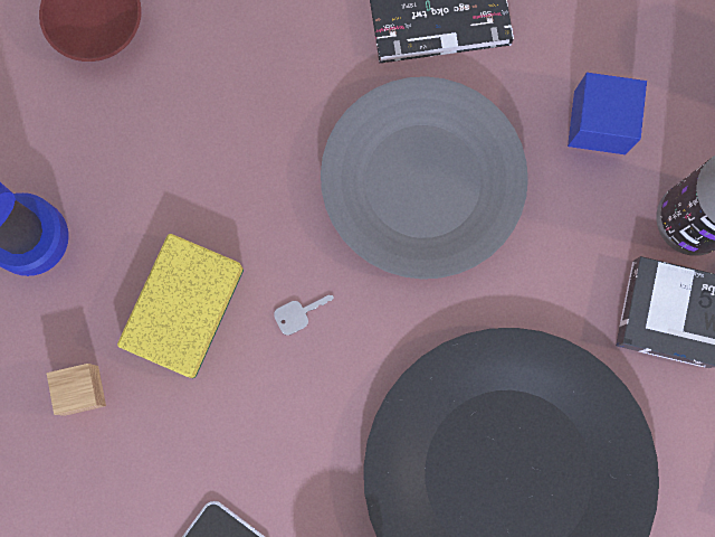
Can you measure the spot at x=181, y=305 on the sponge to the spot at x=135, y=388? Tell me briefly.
8.8 cm or so.
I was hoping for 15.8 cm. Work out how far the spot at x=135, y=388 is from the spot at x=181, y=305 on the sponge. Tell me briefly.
Roughly 8.8 cm in a straight line.
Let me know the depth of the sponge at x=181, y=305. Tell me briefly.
Somewhere near 91 cm.
